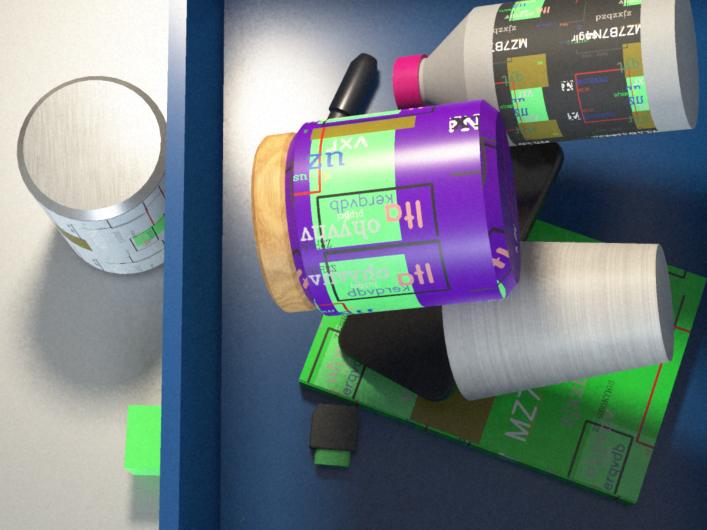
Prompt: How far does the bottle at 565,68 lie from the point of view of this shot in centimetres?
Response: 63.9 centimetres

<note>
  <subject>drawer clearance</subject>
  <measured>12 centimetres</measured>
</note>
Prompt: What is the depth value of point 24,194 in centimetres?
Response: 78.6 centimetres

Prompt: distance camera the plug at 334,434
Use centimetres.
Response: 73.6 centimetres

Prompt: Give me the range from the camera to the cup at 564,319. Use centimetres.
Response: 62.3 centimetres

